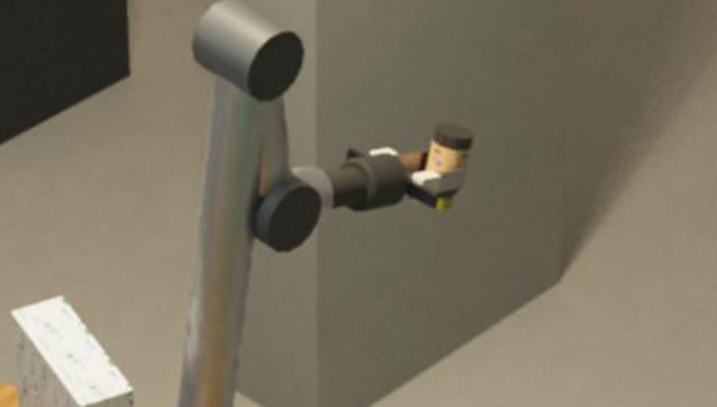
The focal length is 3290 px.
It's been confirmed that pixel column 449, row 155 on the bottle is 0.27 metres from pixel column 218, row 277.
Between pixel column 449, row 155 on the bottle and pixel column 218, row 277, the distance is 0.27 metres.
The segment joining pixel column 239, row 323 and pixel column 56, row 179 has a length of 1.59 metres.
